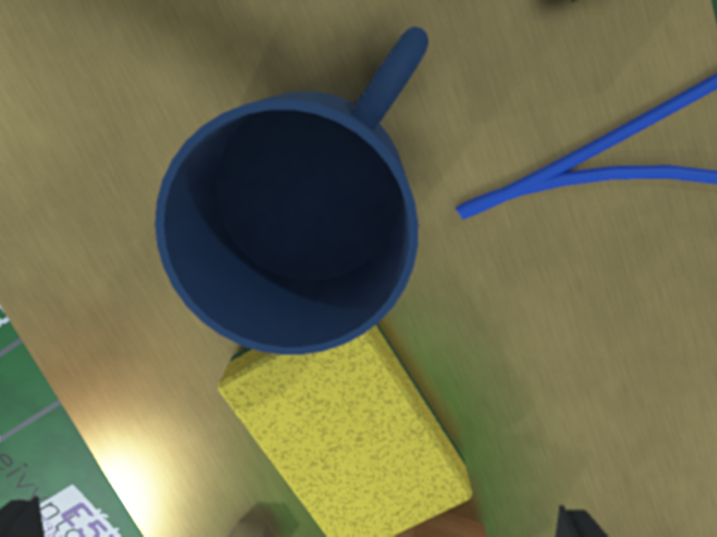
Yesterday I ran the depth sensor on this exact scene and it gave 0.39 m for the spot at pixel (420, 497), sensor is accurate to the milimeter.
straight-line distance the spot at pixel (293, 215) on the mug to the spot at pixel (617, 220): 0.19 m
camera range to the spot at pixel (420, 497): 0.39 m
